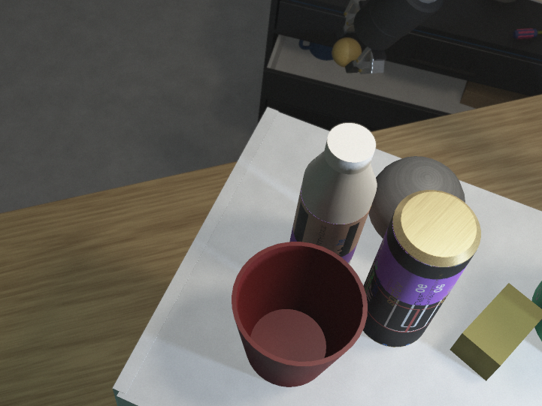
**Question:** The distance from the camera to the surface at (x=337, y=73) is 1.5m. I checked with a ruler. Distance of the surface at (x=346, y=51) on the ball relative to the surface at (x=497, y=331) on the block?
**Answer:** 0.506m.

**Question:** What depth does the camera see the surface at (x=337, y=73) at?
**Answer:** 1.5m.

